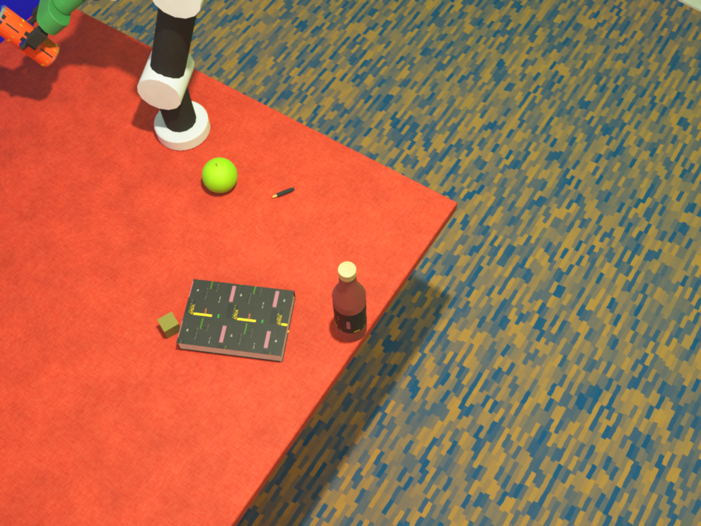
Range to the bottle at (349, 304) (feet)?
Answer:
approximately 4.6 ft
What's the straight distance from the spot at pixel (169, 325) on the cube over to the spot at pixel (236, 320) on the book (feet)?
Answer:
approximately 0.4 ft
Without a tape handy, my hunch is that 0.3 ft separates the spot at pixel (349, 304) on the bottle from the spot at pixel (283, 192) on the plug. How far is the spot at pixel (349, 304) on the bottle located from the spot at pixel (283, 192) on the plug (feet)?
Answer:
approximately 1.3 ft
